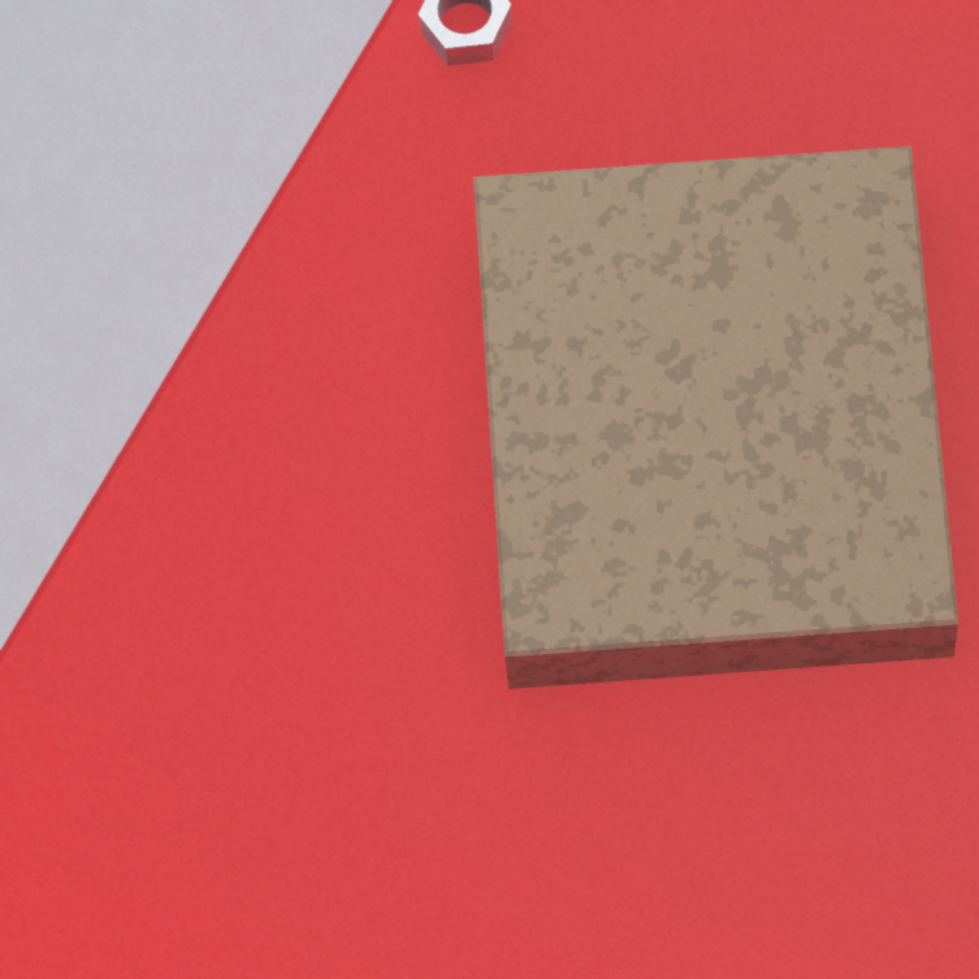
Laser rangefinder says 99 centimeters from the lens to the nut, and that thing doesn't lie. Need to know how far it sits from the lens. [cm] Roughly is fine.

99 centimeters

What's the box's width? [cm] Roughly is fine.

8 centimeters

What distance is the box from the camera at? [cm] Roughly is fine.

95 centimeters

